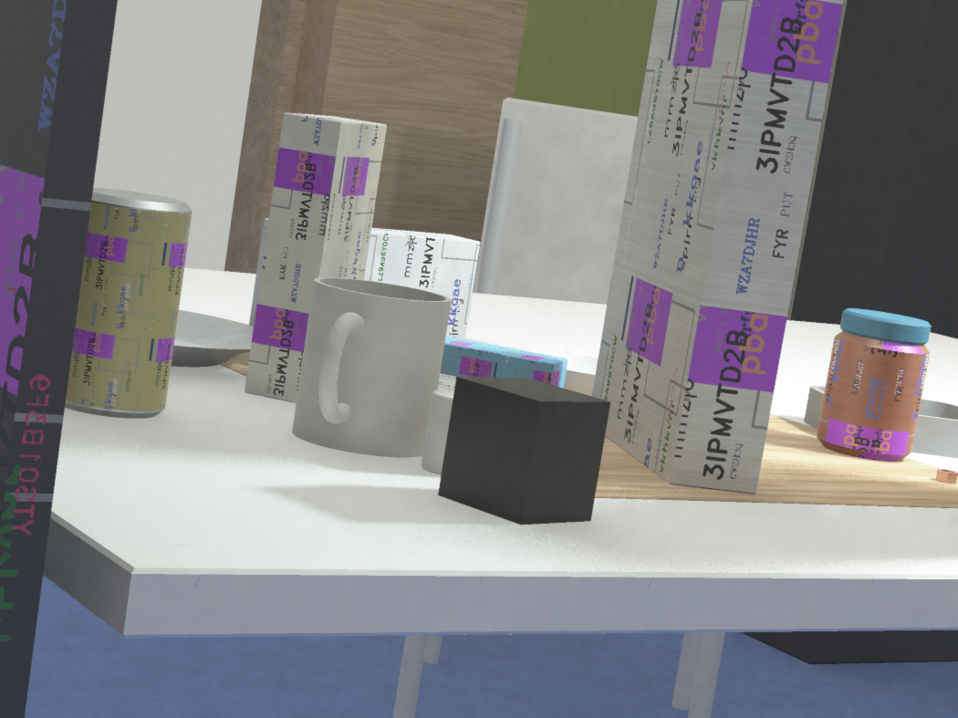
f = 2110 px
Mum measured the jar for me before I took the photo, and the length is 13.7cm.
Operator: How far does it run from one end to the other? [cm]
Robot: 13.7 centimetres
